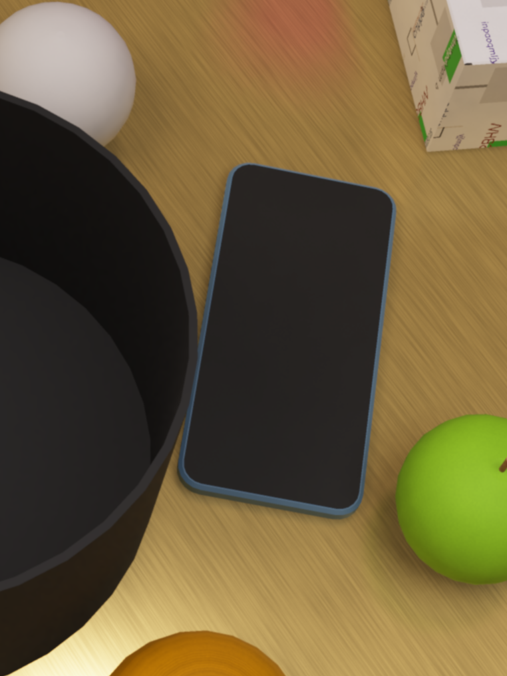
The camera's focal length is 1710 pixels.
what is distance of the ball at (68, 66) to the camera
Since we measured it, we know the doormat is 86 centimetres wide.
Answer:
approx. 68.9 centimetres
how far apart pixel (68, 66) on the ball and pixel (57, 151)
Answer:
approx. 7.2 centimetres
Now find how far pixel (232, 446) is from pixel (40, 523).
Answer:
approx. 8.3 centimetres
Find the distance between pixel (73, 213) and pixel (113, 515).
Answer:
approx. 15.1 centimetres
